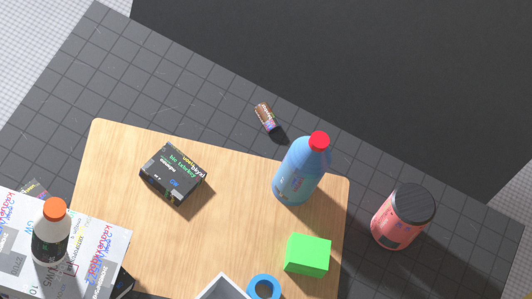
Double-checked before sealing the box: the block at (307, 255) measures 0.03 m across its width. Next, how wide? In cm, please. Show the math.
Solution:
Physical size = 3.0 cm (as stated)
So the width is 3.0 cm.
